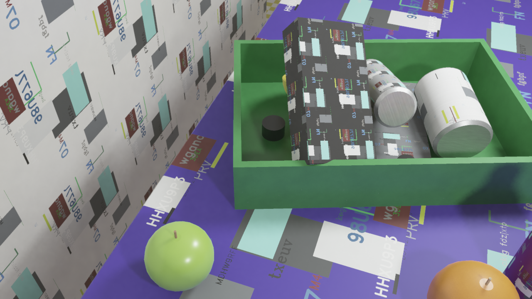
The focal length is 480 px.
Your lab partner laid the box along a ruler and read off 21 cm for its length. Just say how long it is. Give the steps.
True span = 21.0 cm (given)
Answer: 21.0 cm
